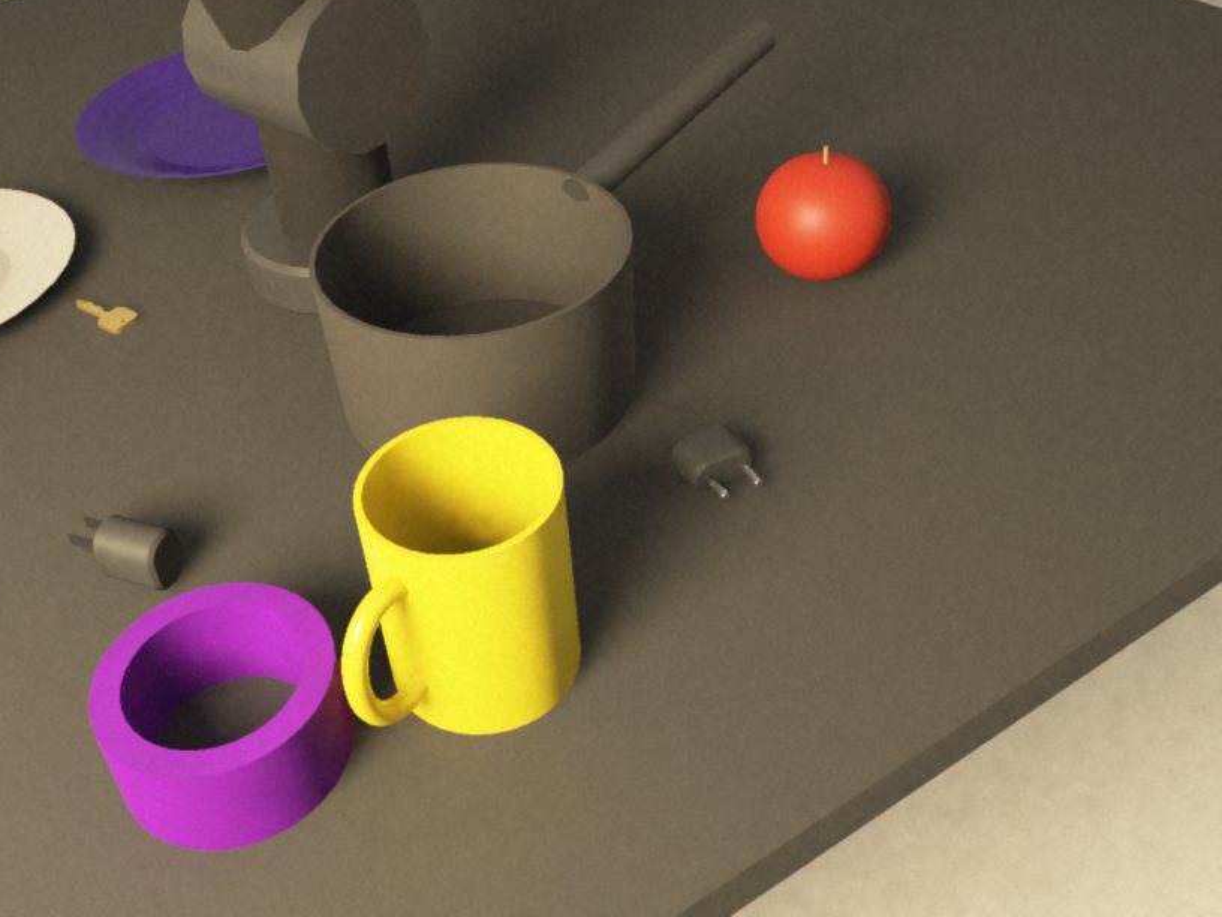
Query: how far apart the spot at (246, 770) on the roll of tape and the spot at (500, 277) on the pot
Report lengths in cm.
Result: 37.7
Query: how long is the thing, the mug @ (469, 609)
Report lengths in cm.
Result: 13.3
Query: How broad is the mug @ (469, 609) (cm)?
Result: 8.5
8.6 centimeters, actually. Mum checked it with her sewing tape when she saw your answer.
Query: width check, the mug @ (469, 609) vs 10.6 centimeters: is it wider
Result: No
